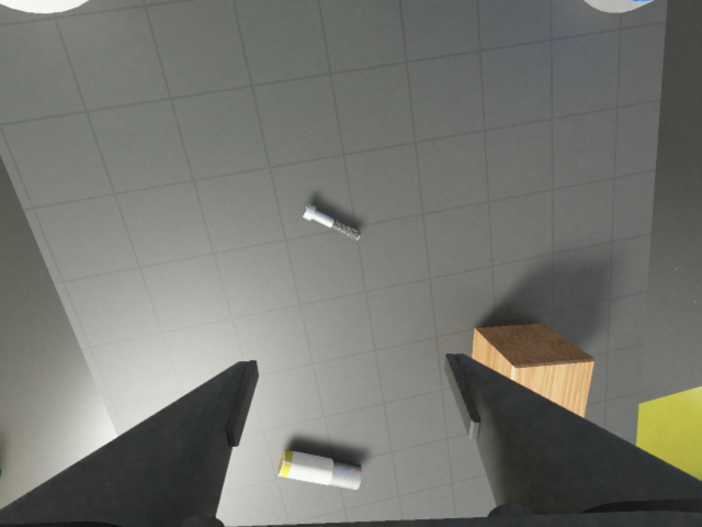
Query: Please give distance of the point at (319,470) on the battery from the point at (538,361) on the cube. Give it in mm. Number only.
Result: 140
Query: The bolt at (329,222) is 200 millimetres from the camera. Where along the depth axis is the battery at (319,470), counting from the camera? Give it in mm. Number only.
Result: 234
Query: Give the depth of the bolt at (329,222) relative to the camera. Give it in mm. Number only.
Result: 200
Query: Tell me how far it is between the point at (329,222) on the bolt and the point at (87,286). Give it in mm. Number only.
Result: 130
